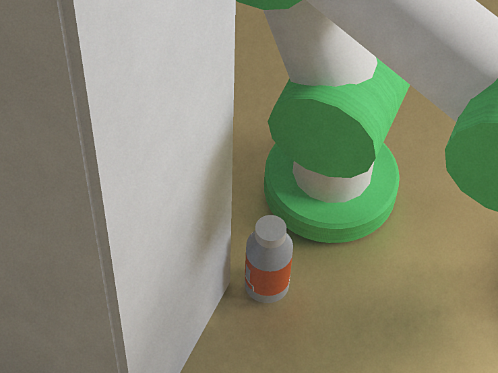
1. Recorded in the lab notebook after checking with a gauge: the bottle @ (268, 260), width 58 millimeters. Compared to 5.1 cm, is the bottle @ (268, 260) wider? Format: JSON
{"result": true}
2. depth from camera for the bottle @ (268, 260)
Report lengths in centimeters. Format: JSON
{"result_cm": 139}
